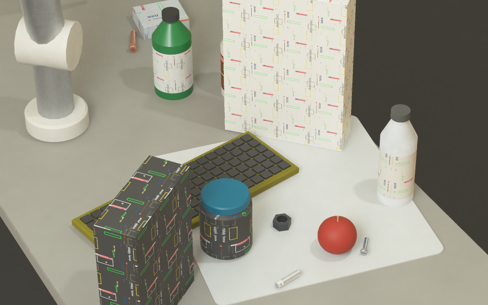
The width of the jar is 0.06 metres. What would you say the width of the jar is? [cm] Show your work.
Real size ≈ 6.0 cm (your figure)
Answer: 6.0 cm
